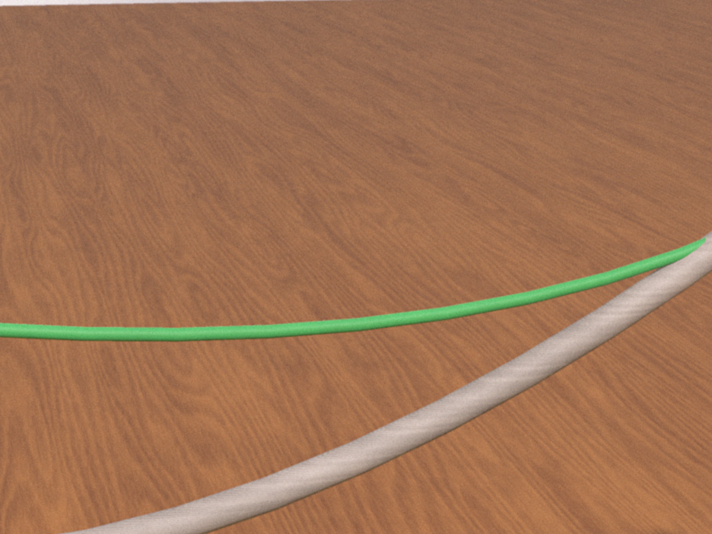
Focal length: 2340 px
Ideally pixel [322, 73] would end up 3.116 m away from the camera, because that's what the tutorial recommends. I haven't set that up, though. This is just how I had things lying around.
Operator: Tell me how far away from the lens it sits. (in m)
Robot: approximately 3.329 m
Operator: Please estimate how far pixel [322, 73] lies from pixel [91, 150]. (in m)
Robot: approximately 0.807 m
